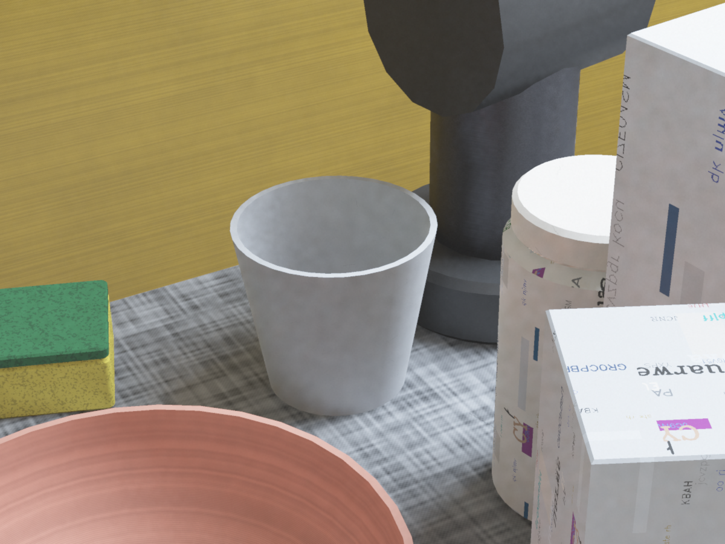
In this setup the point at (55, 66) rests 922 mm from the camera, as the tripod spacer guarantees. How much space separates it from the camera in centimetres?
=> 92.2 cm.
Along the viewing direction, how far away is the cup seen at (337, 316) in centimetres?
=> ~62.6 cm.
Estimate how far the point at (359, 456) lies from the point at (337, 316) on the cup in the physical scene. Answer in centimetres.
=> ~6.4 cm.
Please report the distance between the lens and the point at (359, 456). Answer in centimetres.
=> ~64 cm.
